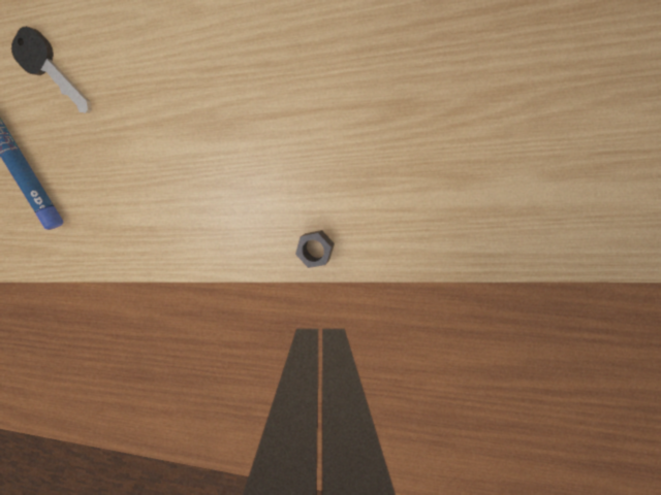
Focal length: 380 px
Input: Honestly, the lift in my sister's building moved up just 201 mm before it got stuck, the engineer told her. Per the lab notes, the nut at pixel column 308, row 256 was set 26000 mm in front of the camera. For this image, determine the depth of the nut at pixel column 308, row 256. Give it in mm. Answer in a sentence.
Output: About 188 mm, going by the photo. Is 26000 mm a typo?
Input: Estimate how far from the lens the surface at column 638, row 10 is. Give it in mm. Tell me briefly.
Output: Maybe 139 mm.
